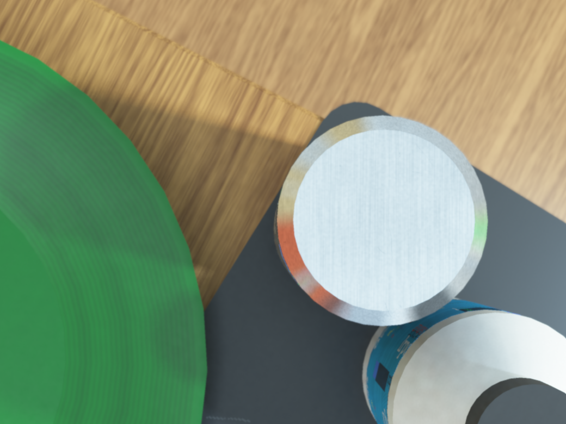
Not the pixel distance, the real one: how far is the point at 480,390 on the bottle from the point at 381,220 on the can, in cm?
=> 5.5 cm
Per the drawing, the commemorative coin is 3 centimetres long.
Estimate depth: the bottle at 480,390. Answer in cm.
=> 27 cm
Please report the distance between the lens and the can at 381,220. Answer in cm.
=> 25.4 cm
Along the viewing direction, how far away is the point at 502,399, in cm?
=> 25.3 cm
